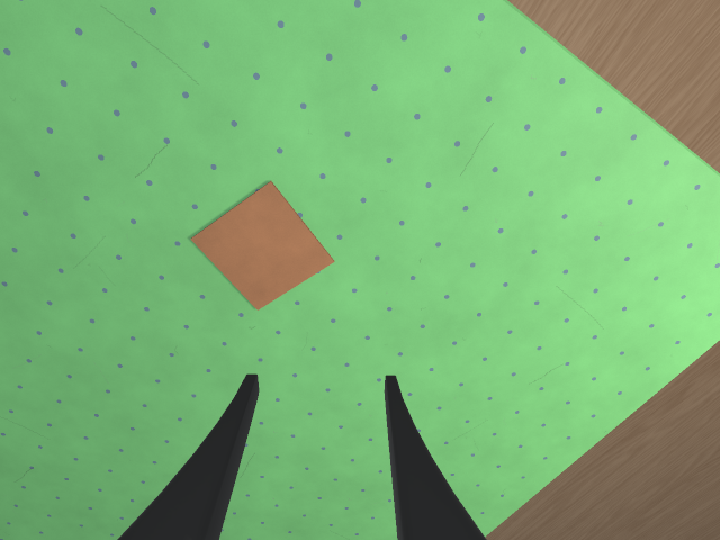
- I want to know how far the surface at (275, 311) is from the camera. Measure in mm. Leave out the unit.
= 370
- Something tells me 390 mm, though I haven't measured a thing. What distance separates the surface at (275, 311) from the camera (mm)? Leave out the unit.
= 370
